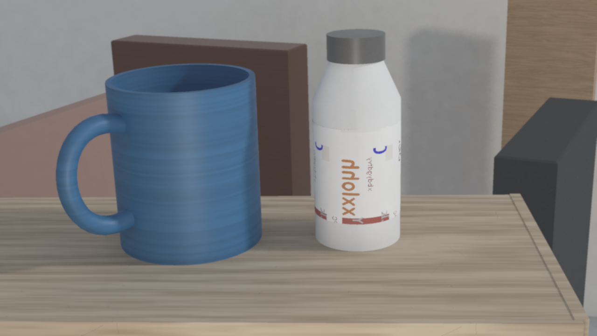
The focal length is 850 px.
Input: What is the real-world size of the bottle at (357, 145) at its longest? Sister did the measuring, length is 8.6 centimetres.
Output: 8.6 centimetres
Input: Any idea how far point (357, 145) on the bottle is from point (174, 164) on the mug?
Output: Approximately 6.8 centimetres
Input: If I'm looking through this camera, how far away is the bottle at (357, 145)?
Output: Approximately 32.2 centimetres
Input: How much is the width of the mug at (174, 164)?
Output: Approximately 7.8 centimetres
